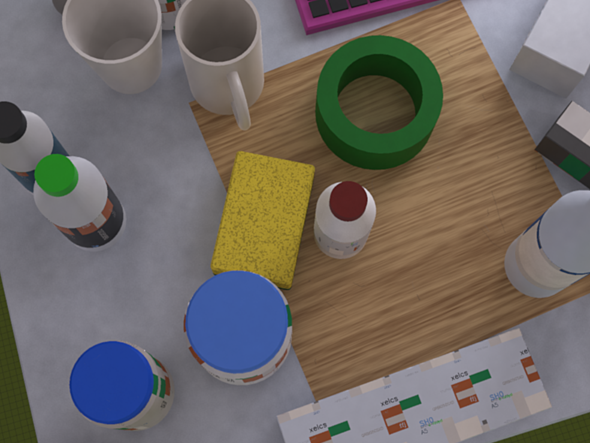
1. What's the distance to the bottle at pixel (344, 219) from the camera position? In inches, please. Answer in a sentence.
The bottle at pixel (344, 219) has a depth from the camera of 28 in.
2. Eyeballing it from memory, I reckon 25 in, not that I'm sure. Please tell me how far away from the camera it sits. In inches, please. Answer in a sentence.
Seen from the camera, the bottle at pixel (344, 219) lies at a depth of 28 in.
